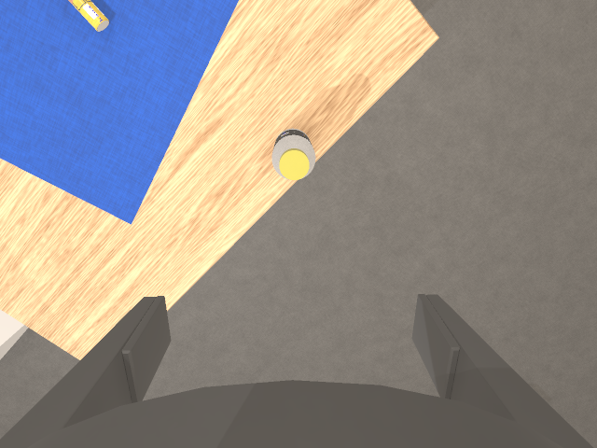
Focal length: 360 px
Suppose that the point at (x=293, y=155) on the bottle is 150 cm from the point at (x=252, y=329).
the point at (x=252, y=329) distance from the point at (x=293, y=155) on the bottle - 150 cm
